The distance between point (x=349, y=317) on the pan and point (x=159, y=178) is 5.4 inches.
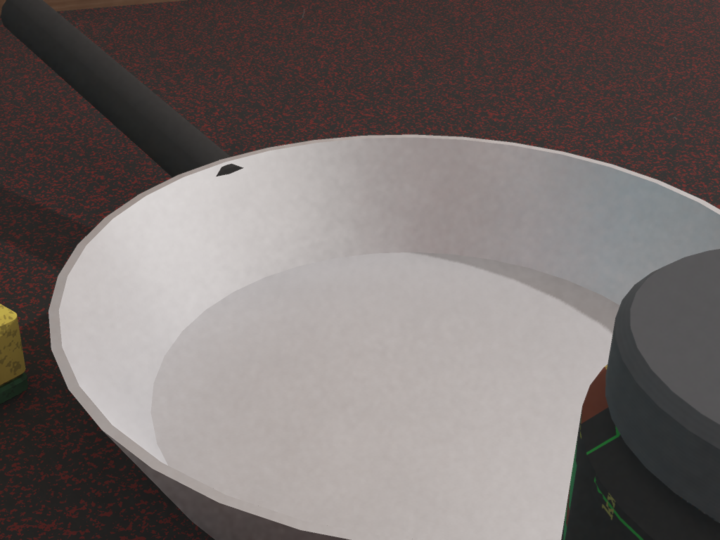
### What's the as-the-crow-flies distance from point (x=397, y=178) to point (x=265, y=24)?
roughly 11.2 inches

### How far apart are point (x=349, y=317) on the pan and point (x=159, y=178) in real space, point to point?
5.4 inches

